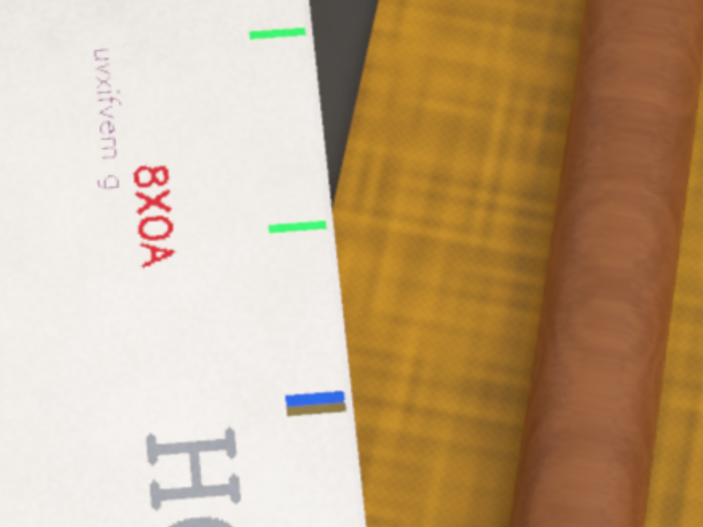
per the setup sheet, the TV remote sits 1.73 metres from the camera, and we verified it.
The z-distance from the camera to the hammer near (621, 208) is 0.6 metres.
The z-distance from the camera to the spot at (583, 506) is 0.58 metres.
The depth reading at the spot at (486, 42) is 0.64 metres.
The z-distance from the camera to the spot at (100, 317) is 0.38 metres.
